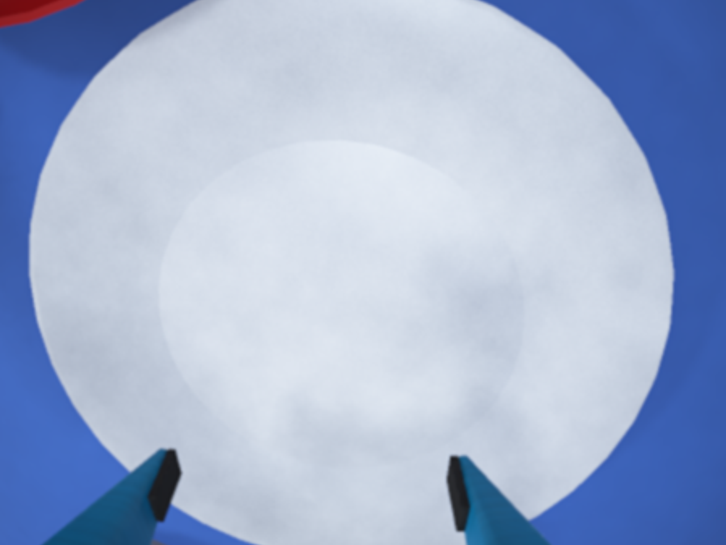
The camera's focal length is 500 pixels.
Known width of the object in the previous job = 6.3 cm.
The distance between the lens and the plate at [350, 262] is 17.4 cm.
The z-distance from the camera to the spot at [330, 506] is 21.6 cm.
